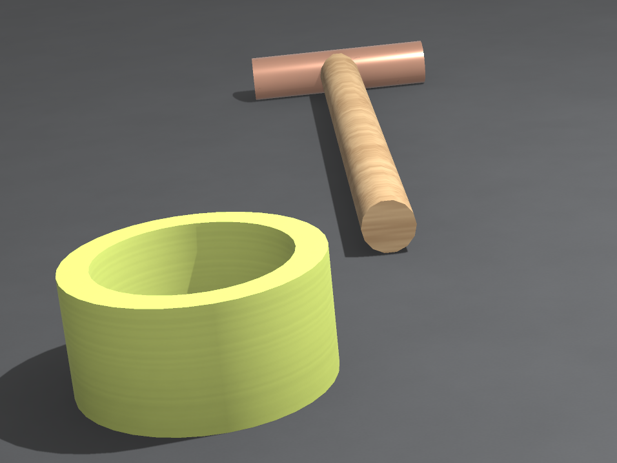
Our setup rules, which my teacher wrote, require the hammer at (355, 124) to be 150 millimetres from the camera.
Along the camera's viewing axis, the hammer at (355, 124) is 776 millimetres out.
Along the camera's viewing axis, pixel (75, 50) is 1167 millimetres out.
